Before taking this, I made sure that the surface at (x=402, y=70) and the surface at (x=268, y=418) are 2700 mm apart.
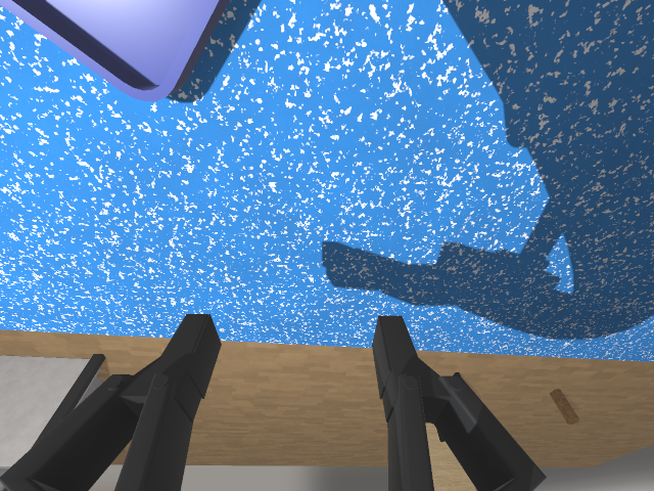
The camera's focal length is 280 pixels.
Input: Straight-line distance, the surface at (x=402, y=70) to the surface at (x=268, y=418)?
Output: 2700 mm, going by the figure you gave.
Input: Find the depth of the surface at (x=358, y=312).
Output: That's 236 mm.
